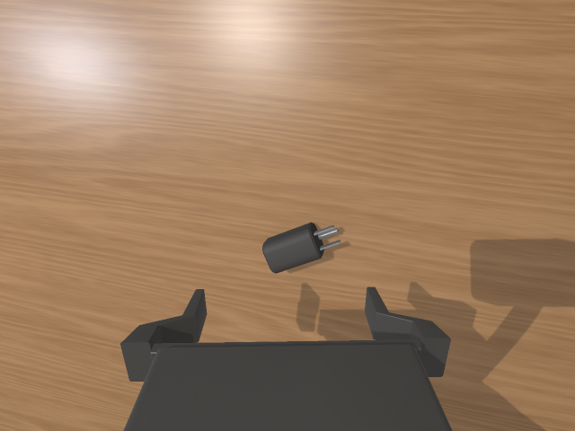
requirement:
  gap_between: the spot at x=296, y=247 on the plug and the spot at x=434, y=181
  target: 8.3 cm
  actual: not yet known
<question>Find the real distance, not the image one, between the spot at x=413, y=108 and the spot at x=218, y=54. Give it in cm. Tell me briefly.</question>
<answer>About 15.5 cm apart.</answer>
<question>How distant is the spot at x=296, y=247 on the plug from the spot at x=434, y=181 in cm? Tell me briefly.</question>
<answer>~11.5 cm</answer>
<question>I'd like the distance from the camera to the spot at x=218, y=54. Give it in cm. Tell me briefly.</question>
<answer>Roughly 28.6 cm from the viewpoint.</answer>
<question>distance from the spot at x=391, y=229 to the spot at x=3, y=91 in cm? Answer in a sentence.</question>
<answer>The distance is about 36.4 cm.</answer>
